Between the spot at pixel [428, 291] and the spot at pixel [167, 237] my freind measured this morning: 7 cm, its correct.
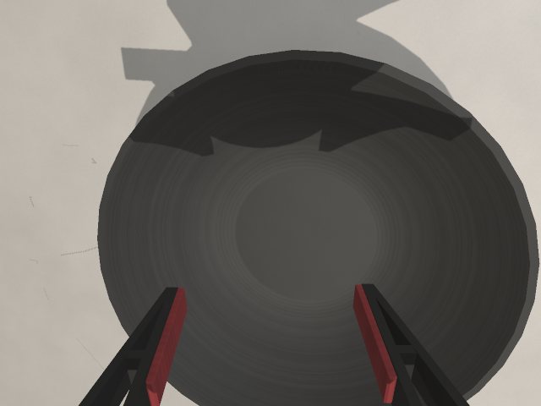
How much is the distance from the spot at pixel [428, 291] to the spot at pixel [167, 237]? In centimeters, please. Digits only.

7

